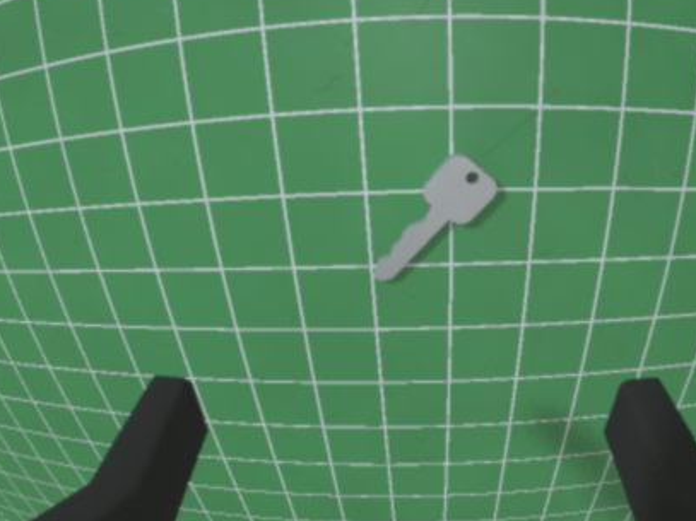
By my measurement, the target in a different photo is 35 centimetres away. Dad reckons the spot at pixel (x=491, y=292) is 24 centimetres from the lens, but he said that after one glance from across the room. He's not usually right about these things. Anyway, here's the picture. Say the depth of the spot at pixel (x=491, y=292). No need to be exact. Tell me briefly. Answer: It's roughly 18 centimetres from the lens.
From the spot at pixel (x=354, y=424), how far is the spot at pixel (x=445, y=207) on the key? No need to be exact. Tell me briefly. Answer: About 11 centimetres.
